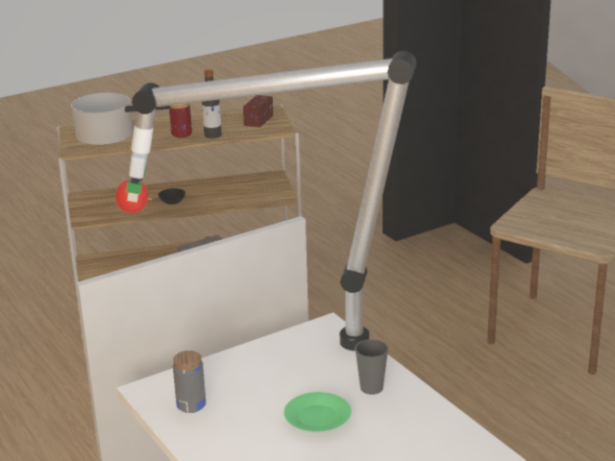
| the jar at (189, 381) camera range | 256 cm |
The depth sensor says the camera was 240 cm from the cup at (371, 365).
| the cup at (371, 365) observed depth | 240 cm |
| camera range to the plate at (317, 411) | 239 cm |
